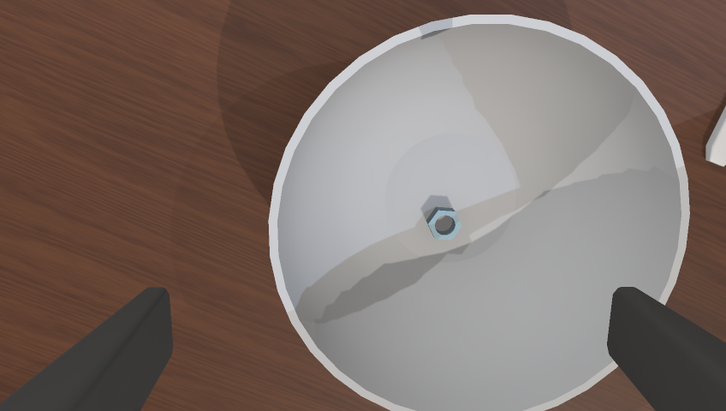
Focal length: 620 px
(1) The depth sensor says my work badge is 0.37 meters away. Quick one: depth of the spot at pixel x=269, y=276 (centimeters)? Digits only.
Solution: 28
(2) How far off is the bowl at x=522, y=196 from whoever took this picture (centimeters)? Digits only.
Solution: 27.3
